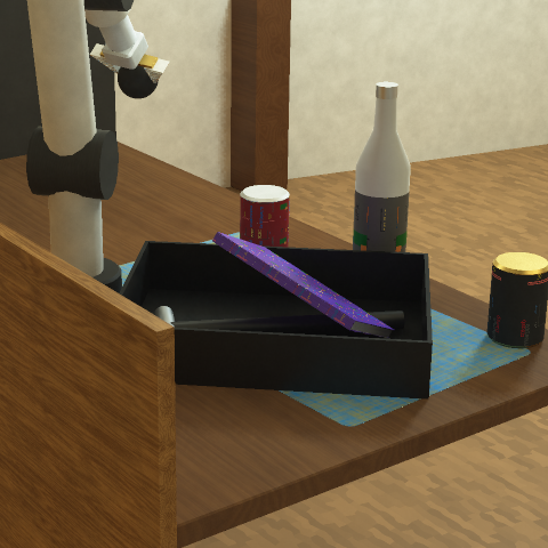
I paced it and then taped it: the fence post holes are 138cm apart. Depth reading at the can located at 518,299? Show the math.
True span ≈ 12.6 cm
Edges: (514, 348), (522, 252)
Apparent span = sqrt((522 - 514)^2 + (348 - 252)^2) = 96 px
Focal length ≈ 1360 px
Distance = focal length * true span / apparent span = 1360 * 12.6 / 96 = 178.5 cm
